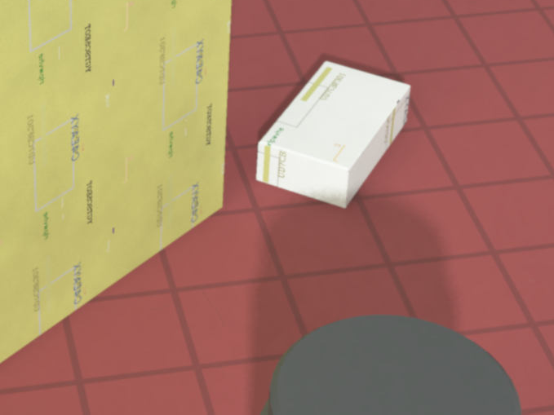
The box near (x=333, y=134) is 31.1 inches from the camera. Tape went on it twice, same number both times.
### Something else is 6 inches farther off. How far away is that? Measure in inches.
37.1 inches

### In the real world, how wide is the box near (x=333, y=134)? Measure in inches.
~1.9 inches

